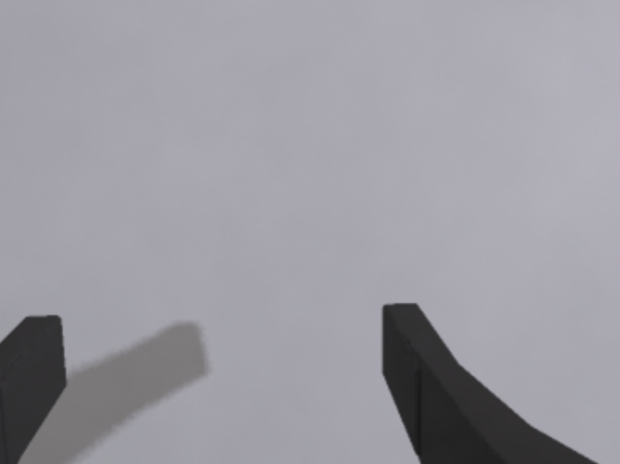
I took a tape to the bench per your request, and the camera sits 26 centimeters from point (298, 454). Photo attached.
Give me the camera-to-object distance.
26 centimeters.
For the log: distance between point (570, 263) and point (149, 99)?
17.8 centimeters.
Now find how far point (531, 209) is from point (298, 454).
13.2 centimeters.
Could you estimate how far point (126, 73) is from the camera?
25.5 centimeters.
